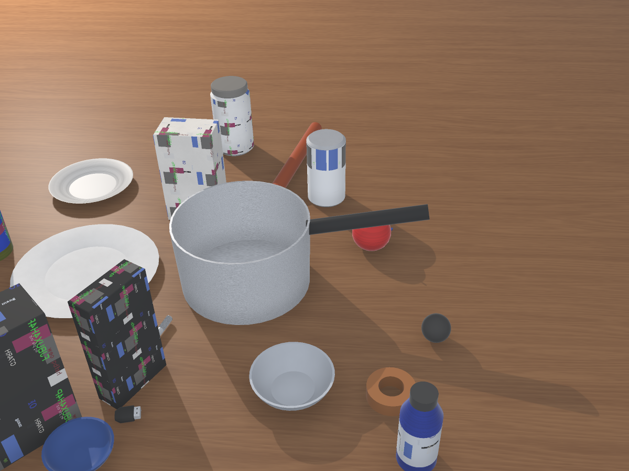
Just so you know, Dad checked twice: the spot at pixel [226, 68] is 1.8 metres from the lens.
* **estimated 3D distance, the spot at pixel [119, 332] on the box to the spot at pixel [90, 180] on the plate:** 0.59 metres
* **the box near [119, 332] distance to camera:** 0.88 metres
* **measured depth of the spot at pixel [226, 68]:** 1.8 metres
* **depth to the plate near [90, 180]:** 1.38 metres
